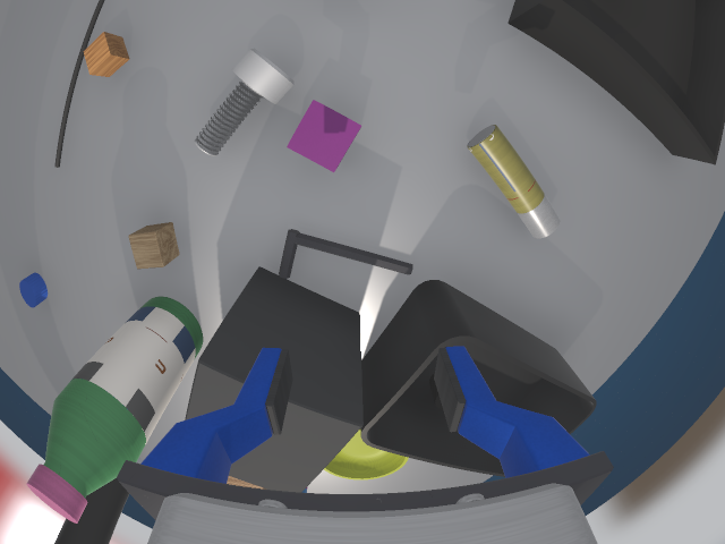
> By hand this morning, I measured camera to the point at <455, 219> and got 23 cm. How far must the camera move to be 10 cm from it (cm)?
13 cm
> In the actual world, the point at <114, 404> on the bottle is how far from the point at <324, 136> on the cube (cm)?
20.9 cm
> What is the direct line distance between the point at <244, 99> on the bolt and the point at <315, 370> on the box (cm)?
16.8 cm
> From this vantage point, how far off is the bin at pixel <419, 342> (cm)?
20.1 cm
